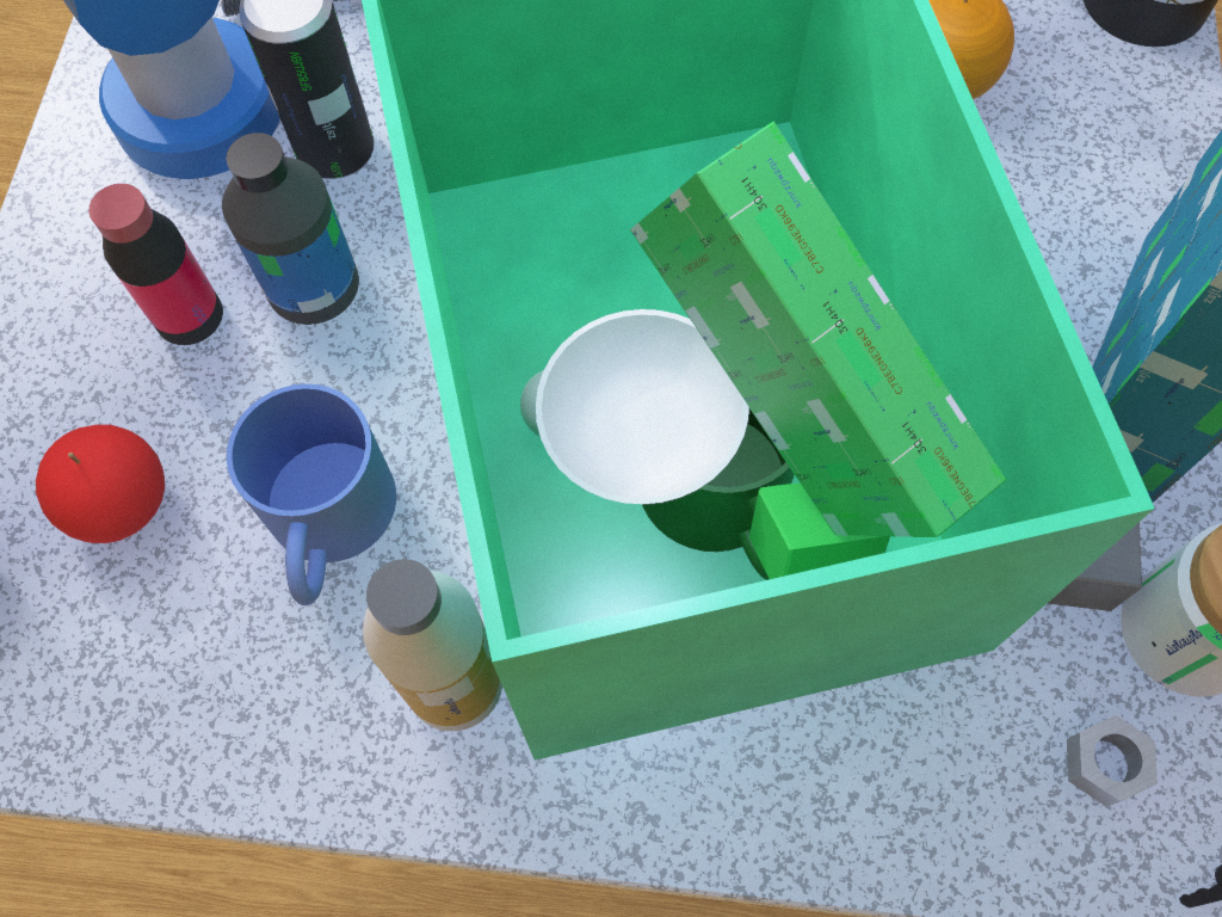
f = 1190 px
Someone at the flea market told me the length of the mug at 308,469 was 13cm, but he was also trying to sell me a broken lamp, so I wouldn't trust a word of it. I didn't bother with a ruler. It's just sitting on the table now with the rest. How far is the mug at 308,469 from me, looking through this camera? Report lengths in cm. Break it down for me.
True size ≈ 10.4 cm
Edge pixels: (269, 393), (354, 556)
Size in the image = √((354 − 269)² + (556 − 393)²) = 184 px
Distance = focal length × true size ÷ size in the image = 1190 × 10.4 ÷ 184 = 67.3 cm
